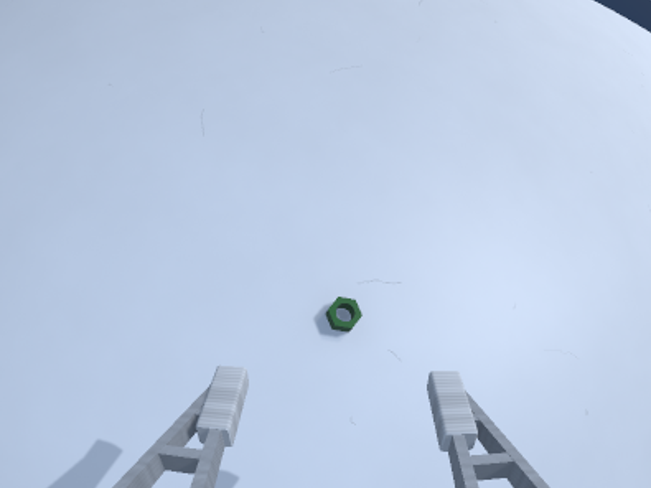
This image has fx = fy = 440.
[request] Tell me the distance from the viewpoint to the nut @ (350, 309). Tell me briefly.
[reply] About 23 cm.
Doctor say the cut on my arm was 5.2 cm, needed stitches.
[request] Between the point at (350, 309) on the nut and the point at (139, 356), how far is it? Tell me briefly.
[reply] About 11.3 cm apart.
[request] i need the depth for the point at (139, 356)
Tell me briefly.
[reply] Somewhere near 20.1 cm.
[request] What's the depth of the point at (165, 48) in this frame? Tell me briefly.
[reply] 29.8 cm or so.
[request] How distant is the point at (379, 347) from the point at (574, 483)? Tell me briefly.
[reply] Just about 15.5 cm.
